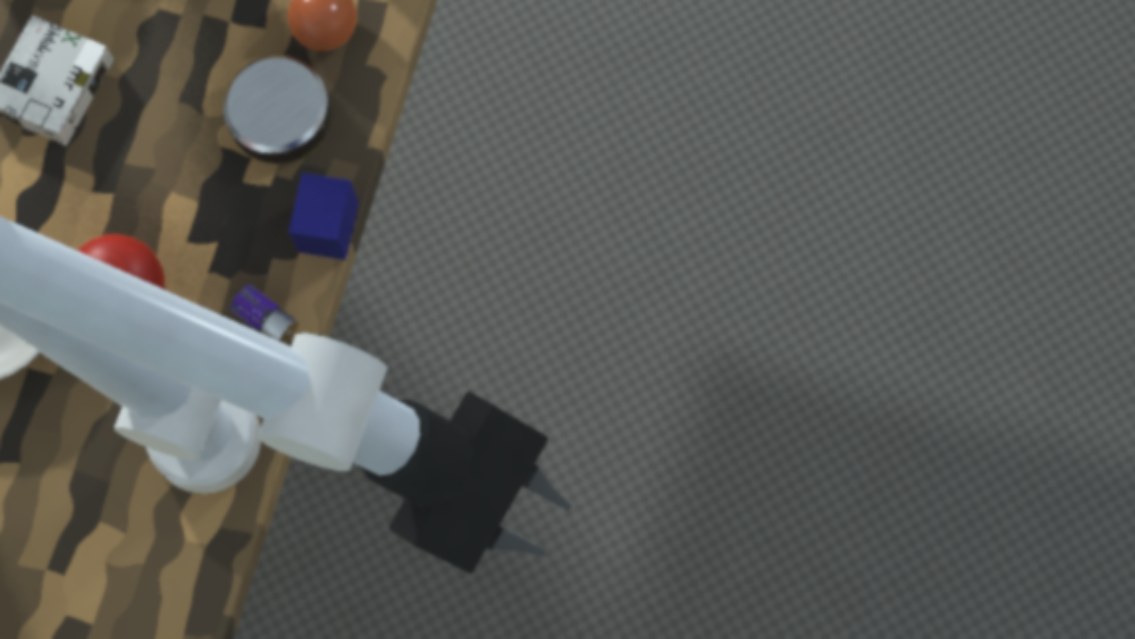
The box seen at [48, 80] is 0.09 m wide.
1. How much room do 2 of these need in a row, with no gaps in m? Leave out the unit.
0.18
